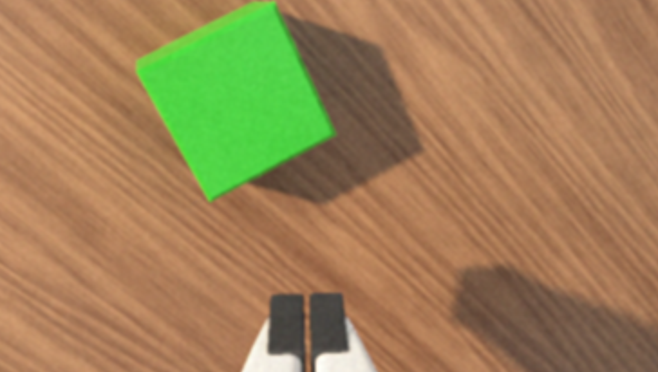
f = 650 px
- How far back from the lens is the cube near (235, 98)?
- The camera is 5.6 inches from the cube near (235, 98).
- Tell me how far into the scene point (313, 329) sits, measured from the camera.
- It's 4.5 inches away.
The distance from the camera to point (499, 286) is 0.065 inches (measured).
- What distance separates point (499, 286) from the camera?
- I think there's been a mix-up: it looks like 8.5 inches, not 0.065 inches.
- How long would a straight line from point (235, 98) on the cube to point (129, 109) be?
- roughly 1.6 inches
